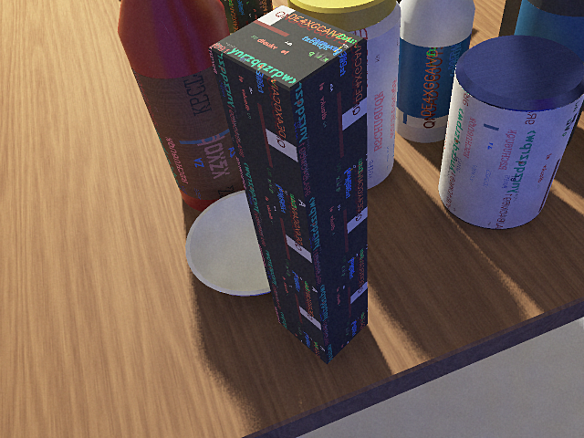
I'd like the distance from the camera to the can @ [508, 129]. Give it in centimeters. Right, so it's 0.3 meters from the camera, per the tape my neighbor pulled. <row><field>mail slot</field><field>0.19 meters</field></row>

30 centimetres

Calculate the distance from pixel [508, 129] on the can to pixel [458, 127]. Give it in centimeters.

About 3.5 centimetres

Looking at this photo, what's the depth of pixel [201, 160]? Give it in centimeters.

About 36.9 centimetres

